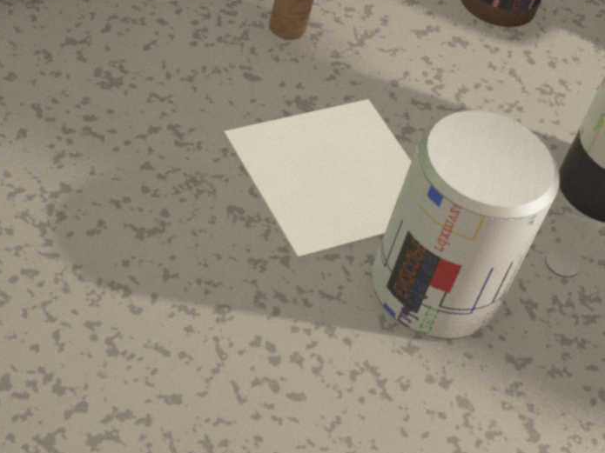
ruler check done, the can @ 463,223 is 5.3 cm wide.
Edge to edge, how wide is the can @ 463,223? 5.3 cm.
